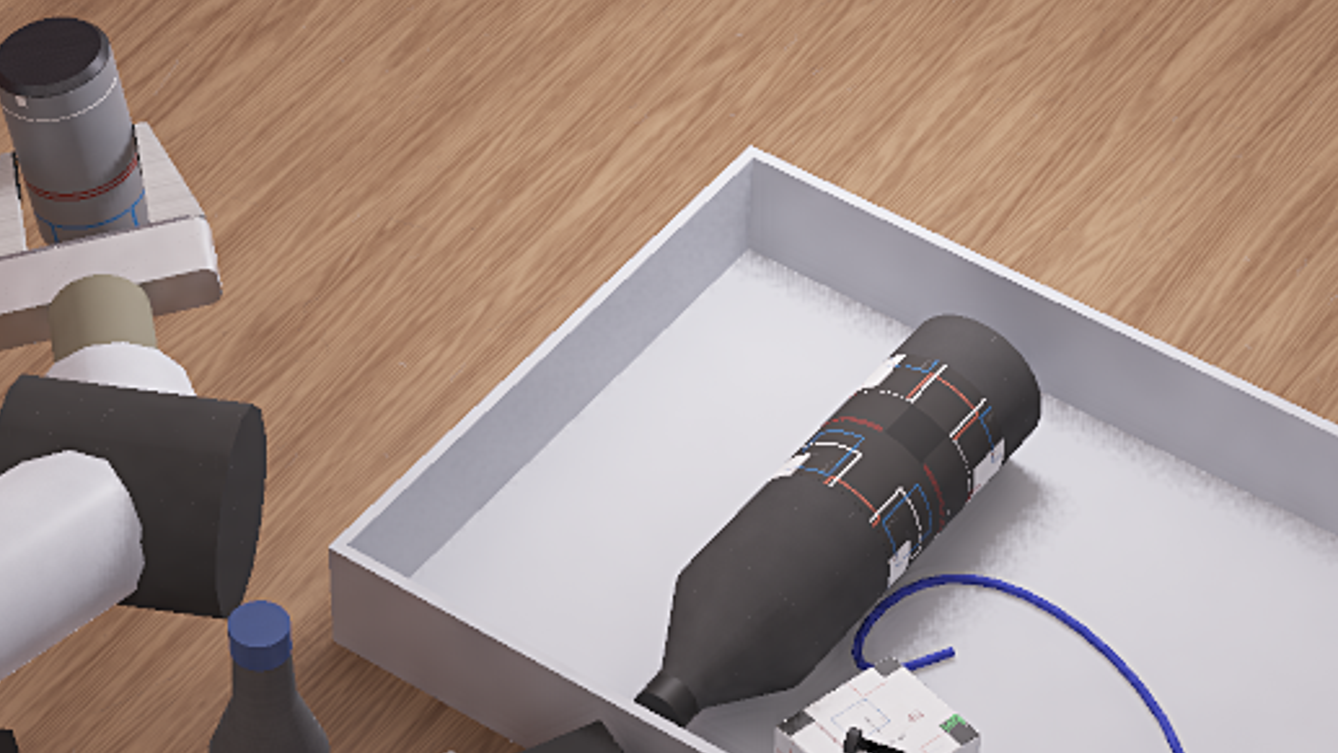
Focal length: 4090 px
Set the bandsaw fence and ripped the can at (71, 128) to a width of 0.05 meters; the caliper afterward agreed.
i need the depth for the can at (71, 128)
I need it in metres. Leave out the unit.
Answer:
1.71
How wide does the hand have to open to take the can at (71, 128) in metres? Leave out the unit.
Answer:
0.05
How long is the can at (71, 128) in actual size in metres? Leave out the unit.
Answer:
0.09
